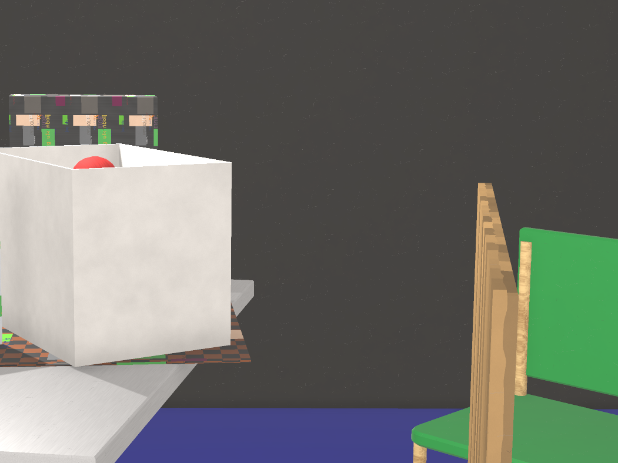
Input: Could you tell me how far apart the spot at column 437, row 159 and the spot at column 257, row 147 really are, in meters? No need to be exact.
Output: 0.6m
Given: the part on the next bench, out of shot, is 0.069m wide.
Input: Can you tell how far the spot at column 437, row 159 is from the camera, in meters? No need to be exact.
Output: 4.2m
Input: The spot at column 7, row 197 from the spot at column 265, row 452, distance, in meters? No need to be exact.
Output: 2.4m
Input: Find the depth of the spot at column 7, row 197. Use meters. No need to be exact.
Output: 1.5m
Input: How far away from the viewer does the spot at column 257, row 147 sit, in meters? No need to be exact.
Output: 4.1m
